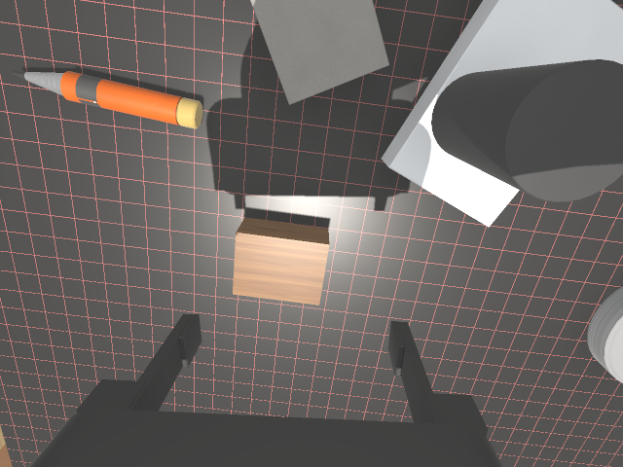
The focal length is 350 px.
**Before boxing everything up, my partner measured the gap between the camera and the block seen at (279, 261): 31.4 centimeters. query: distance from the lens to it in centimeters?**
From what you told me, 31.4 centimeters.

